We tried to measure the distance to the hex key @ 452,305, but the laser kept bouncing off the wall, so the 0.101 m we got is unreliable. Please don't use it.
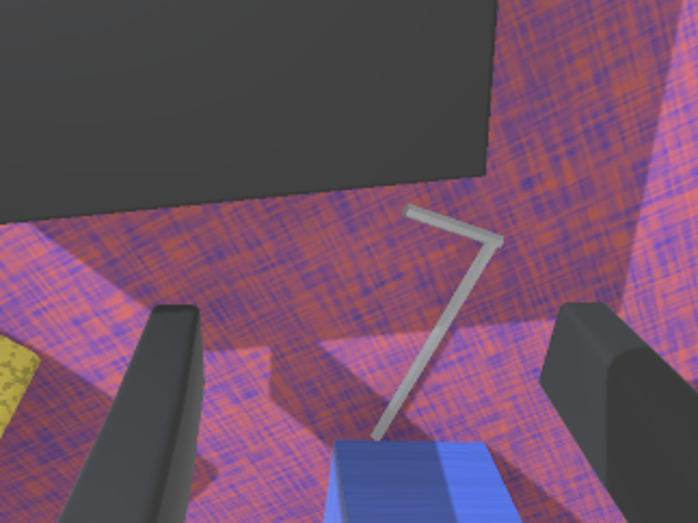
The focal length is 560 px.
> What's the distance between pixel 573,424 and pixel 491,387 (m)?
0.042 m.
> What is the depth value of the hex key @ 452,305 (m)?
0.137 m.
